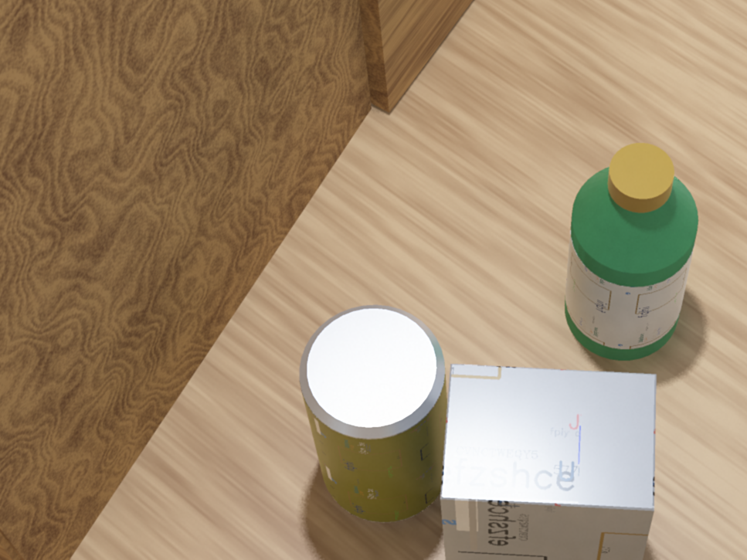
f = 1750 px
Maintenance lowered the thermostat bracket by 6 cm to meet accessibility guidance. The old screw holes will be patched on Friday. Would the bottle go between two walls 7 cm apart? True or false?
true

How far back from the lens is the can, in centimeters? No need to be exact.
I'd estimate 78 cm.

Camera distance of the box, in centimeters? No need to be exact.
Estimated at 72 cm.

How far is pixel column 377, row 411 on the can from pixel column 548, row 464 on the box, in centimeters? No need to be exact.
The distance is about 10 cm.

